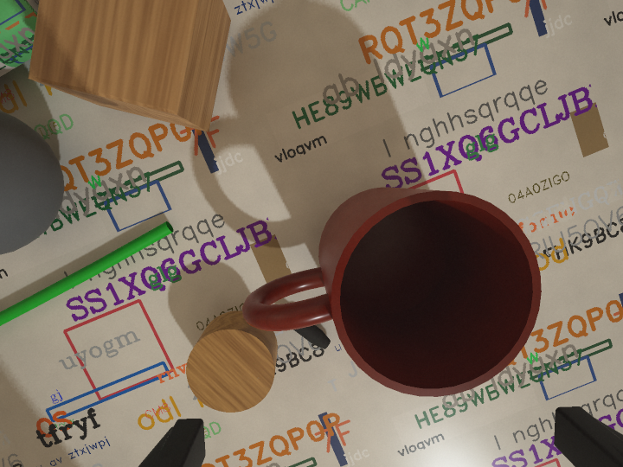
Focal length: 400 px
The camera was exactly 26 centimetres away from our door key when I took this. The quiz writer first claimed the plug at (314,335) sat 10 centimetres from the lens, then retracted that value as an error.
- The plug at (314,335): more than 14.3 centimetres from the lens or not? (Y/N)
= Y
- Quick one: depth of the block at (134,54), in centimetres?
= 14.7
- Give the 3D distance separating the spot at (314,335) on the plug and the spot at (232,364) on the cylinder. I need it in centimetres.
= 4.6
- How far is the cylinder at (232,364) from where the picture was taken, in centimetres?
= 19.3
